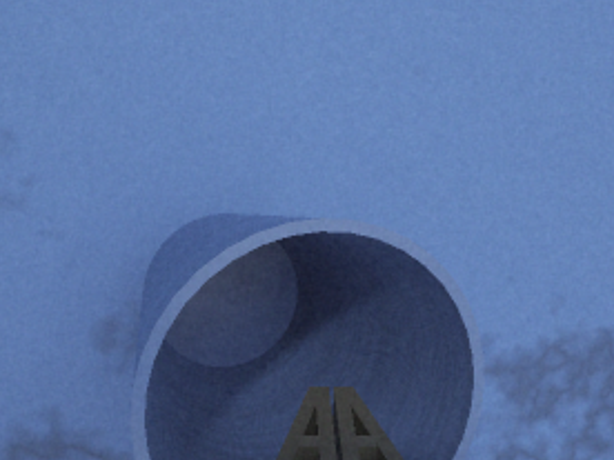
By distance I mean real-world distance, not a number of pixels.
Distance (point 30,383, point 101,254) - 5.2 centimeters
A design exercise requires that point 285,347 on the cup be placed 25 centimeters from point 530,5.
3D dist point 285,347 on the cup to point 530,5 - 16.6 centimeters
